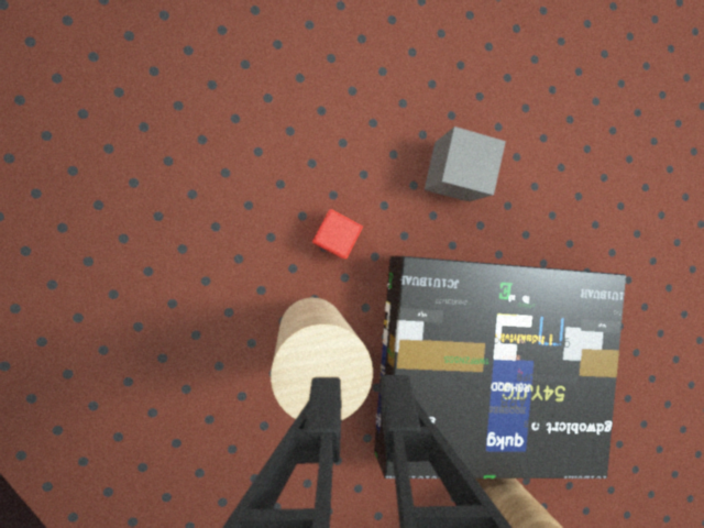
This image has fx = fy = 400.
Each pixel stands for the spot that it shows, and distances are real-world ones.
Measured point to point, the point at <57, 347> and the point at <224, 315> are 8.5 cm apart.
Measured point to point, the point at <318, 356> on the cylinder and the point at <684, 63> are 30 cm apart.
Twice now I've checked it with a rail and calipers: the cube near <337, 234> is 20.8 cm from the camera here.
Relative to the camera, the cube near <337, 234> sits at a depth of 20.8 cm.
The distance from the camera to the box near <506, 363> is 21.3 cm.
